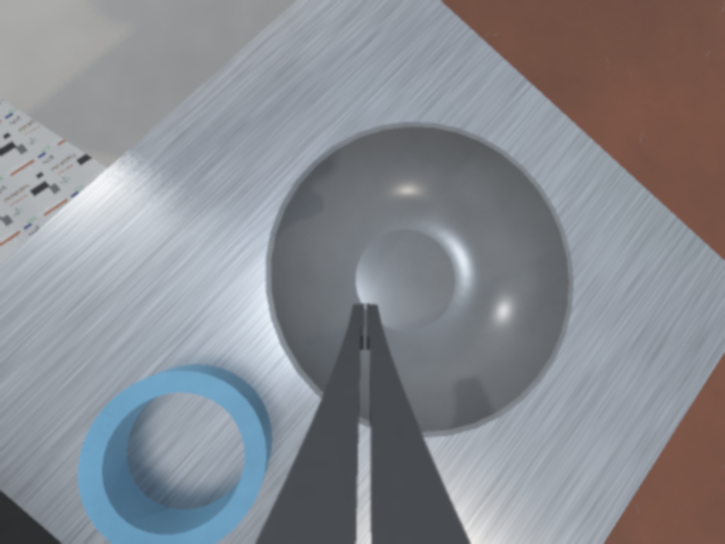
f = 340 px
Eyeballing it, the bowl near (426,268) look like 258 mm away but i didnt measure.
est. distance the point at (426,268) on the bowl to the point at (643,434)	203 mm
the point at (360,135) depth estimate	194 mm
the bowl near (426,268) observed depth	241 mm
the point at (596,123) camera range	276 mm
